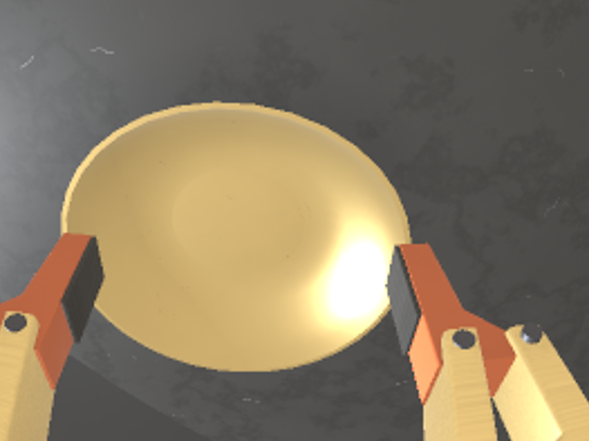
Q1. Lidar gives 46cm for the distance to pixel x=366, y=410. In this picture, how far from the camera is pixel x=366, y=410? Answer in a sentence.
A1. The answer is 46cm.

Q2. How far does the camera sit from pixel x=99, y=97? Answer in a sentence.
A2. That's 26.6cm.

